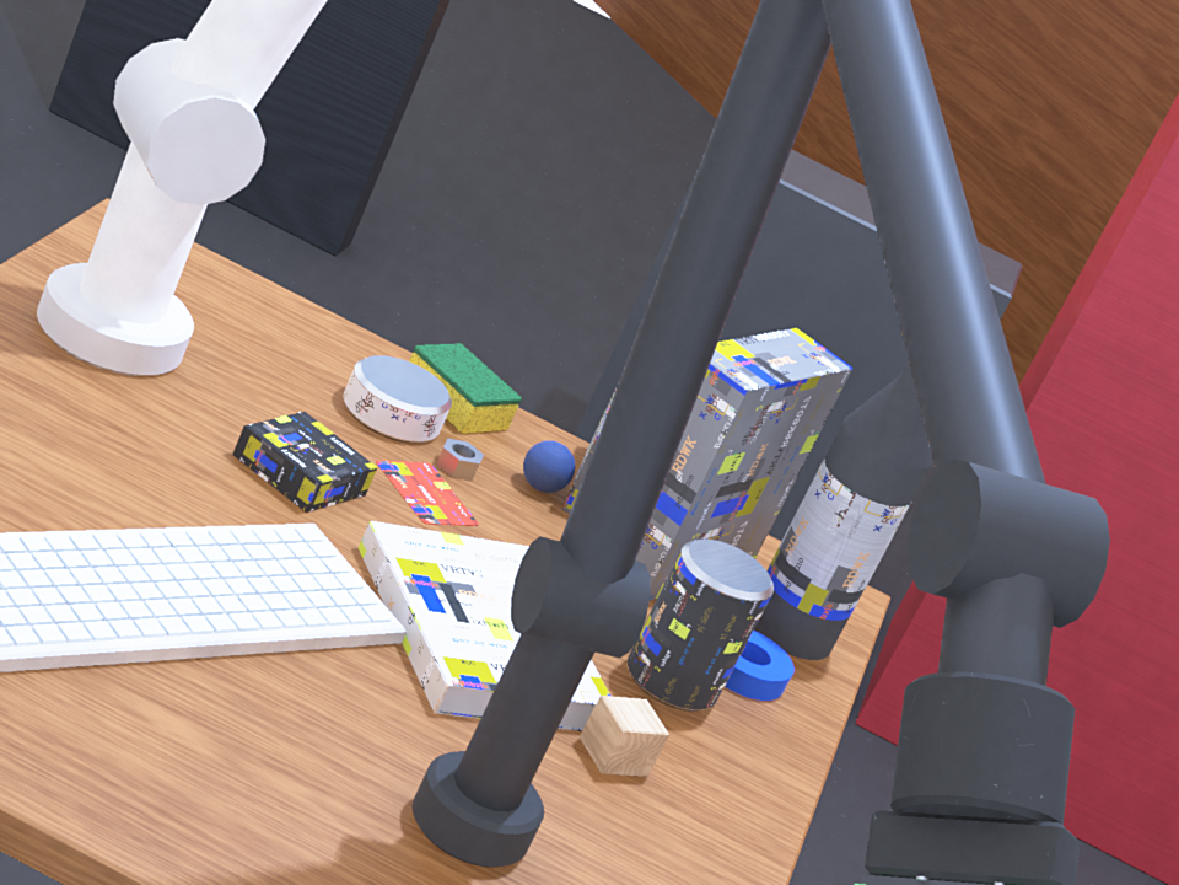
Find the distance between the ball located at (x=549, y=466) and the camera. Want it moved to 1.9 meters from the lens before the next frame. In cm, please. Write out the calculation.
Real span ~ 4.1 cm
Edges: (523, 466), (574, 466)
Apparent span = 574 - 523 = 51 px
Focal length ~ 2620 px
Depth = focal length * real span / apparent span = 2620 * 4.1 / 51 = 210.6 cm
